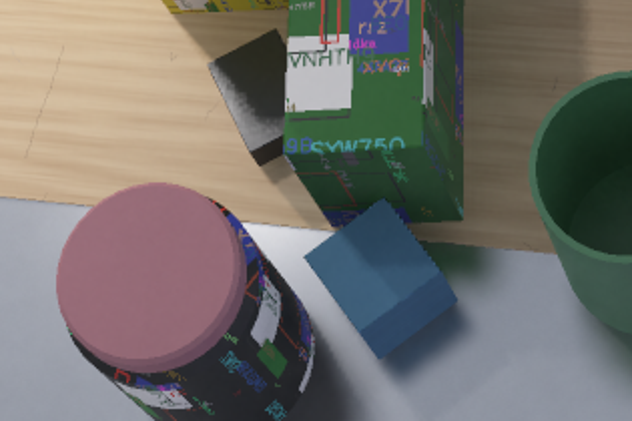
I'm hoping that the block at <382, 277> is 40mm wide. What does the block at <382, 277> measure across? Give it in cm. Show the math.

Depth ≈ 106.4 cm
Endpoints: (342, 307), (422, 247)
Size in the image = √((422 − 342)² + (307 − 247)²) = 100 px
Focal length ≈ 2510 px
Real size = depth × size in the image ÷ focal length = 106.4 × 100 ÷ 2510 = 4.2 cm
